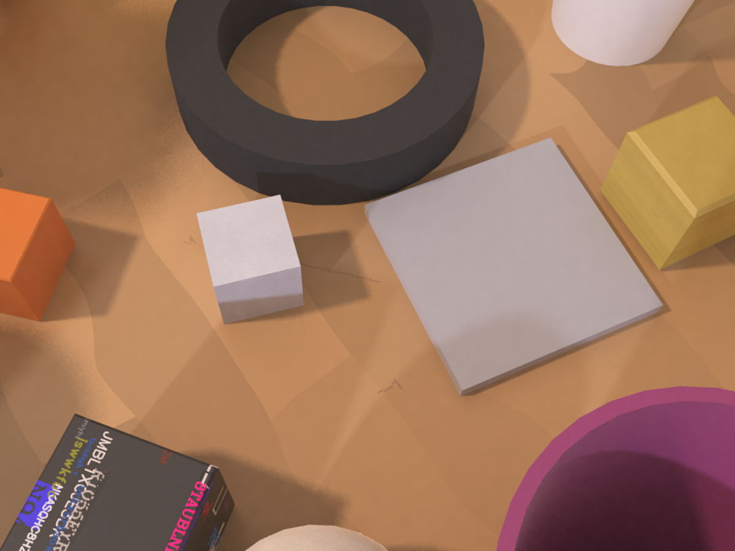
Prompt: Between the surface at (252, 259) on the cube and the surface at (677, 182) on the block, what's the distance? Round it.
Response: 0.13 m

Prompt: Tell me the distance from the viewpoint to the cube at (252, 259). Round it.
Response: 0.26 m

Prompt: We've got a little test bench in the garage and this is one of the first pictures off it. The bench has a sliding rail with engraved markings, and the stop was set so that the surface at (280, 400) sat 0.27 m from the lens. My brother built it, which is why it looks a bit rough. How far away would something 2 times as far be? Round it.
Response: 0.54 m

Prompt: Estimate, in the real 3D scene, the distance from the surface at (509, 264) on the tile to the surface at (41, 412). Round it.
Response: 0.16 m

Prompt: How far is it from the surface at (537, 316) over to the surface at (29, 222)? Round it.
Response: 0.16 m

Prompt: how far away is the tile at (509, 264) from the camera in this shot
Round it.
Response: 0.29 m

